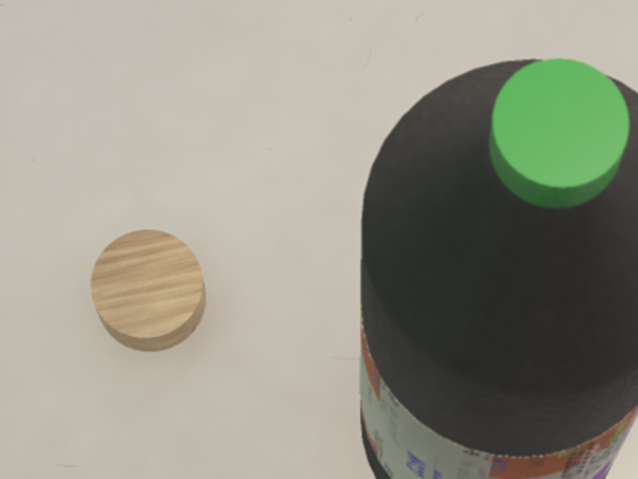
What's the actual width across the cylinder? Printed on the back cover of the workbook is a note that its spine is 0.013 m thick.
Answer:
approx. 0.037 m
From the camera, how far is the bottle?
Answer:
approx. 0.577 m
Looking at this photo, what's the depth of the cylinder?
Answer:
approx. 0.832 m
